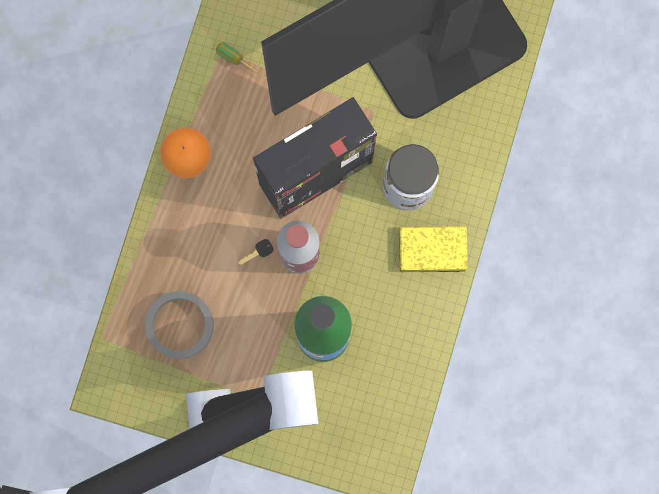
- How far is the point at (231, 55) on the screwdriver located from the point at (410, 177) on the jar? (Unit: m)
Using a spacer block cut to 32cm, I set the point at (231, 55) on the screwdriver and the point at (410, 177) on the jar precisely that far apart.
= 0.32
